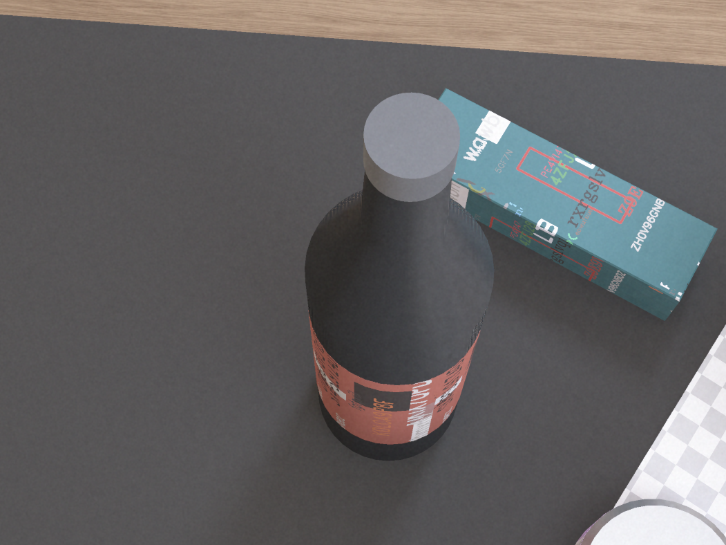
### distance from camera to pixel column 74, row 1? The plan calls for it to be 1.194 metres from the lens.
1.67 metres

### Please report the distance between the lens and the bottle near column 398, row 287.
0.432 metres

